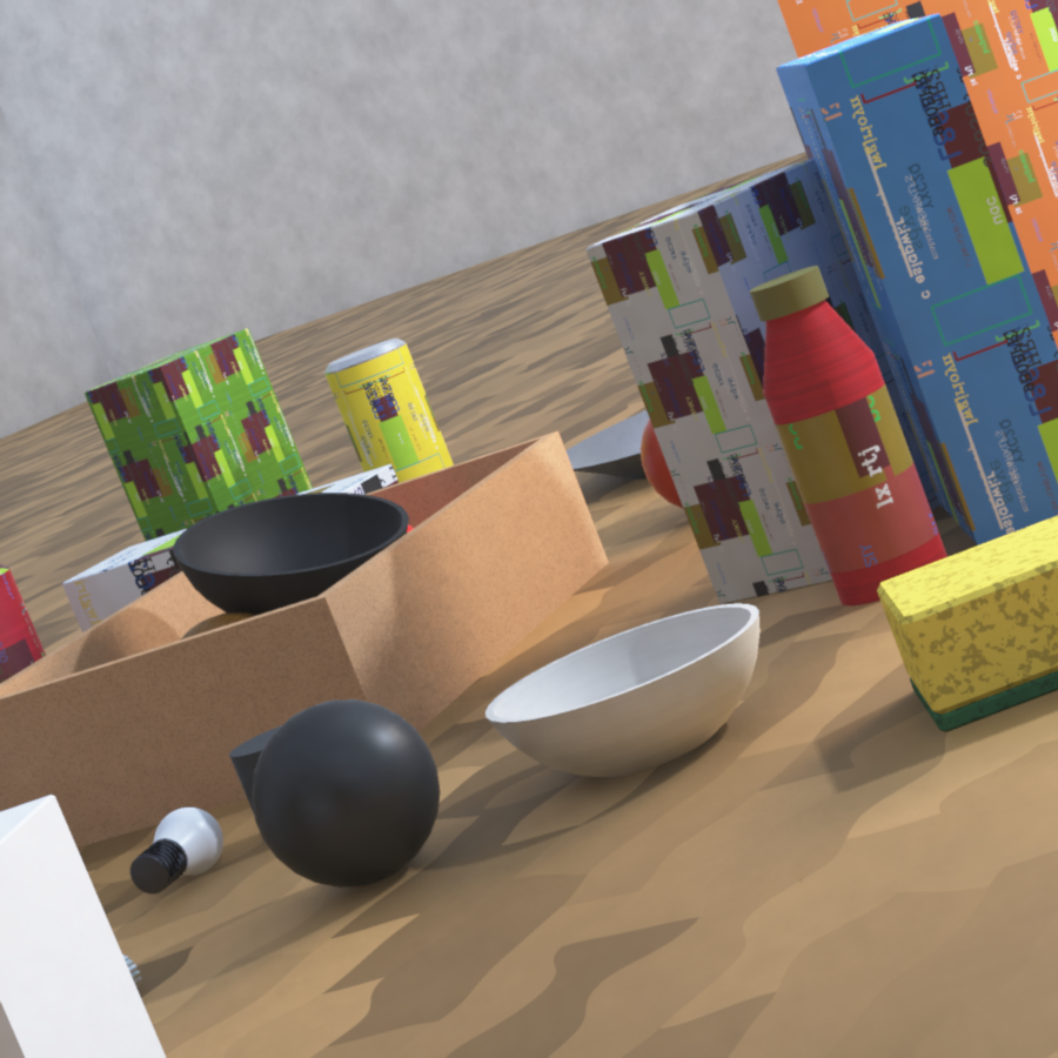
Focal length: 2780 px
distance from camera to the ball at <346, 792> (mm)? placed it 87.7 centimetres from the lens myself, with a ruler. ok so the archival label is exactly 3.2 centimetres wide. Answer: 877 mm
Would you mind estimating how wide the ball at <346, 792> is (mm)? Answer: 59 mm
